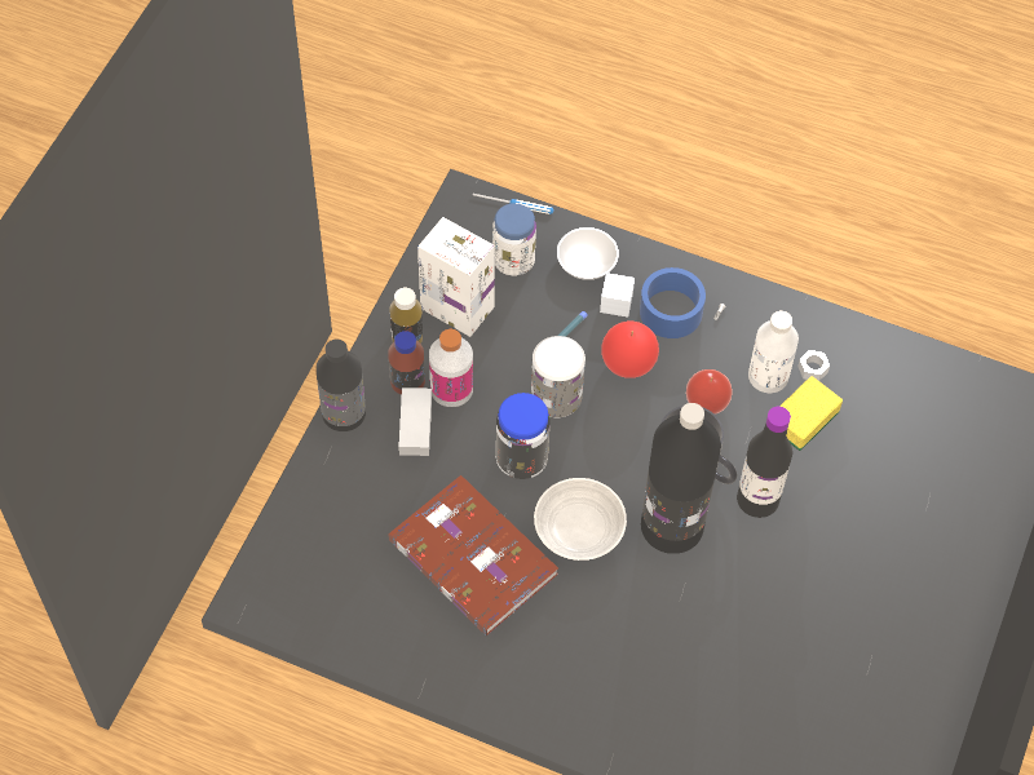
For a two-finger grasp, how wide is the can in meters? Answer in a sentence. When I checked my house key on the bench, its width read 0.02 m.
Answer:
The true width of the can is 0.07 m.
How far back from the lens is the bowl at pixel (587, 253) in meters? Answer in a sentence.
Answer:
The bowl at pixel (587, 253) is at a depth of 3.01 m.
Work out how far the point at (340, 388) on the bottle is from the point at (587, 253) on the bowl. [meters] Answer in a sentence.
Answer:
Measured in 3D, the distance from the point at (340, 388) on the bottle to the point at (587, 253) on the bowl is 0.48 m.
